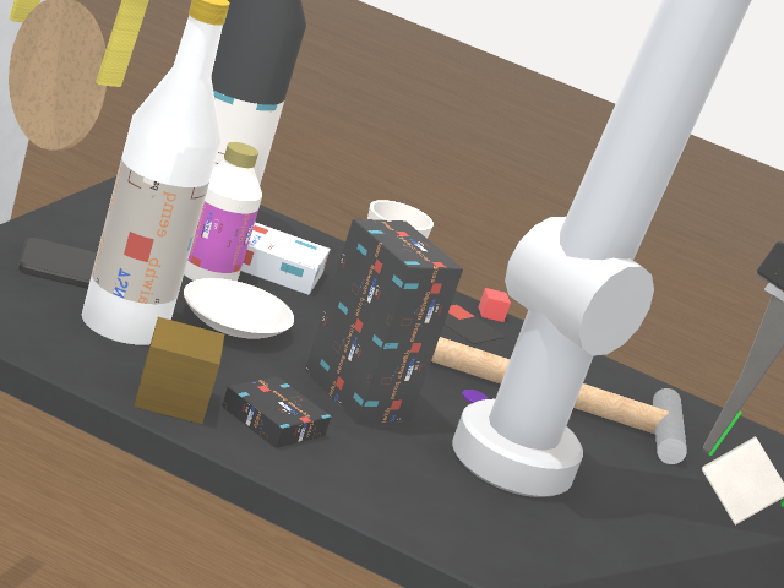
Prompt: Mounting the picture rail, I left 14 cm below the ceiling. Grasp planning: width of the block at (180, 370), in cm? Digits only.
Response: 6

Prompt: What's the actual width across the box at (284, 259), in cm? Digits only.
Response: 8

